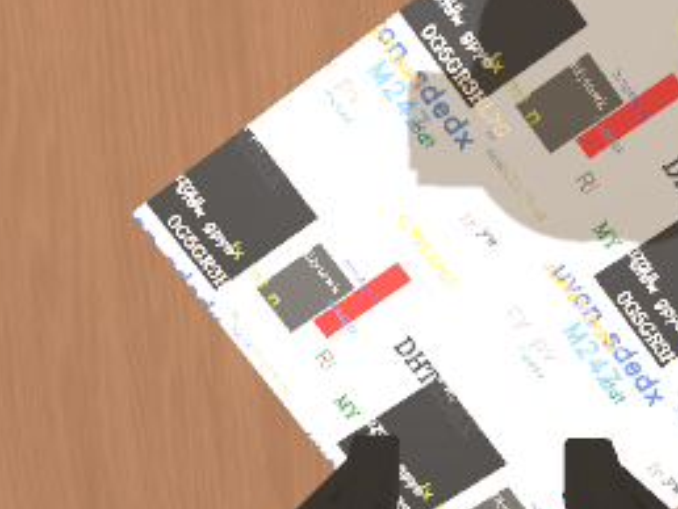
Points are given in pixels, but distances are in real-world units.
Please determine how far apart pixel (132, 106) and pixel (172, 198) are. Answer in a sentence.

Going straight from pixel (132, 106) to pixel (172, 198) covers 1.4 inches.

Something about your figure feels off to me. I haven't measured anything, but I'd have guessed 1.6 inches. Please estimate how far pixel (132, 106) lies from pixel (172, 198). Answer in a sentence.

In the real scene, pixel (132, 106) and pixel (172, 198) are separated by 1.4 inches, point to point.

